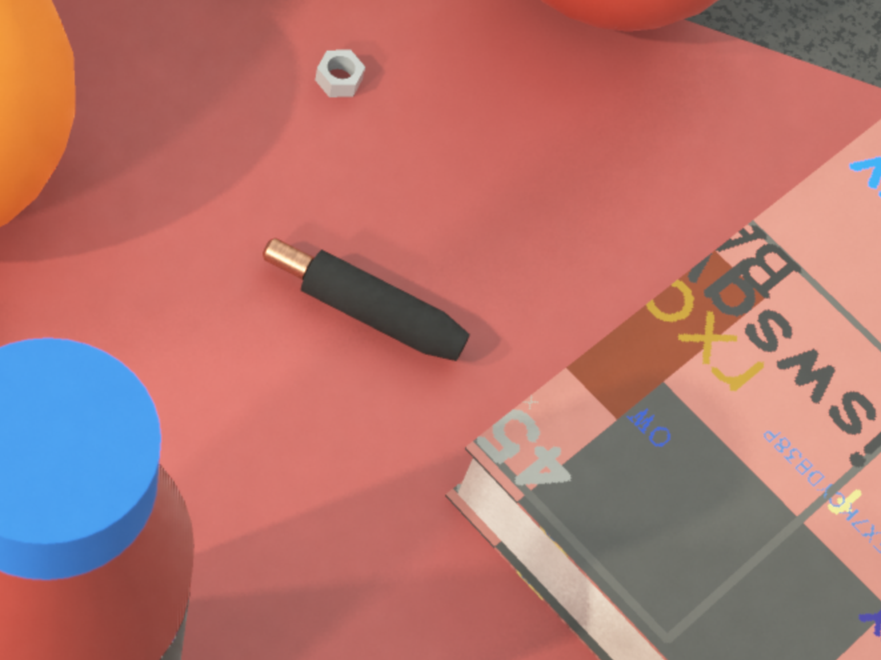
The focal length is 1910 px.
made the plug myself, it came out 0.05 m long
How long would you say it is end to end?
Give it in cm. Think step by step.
Physical size = 5.0 cm (as stated)
There's nothing to calculate: the length is 5.0 cm.
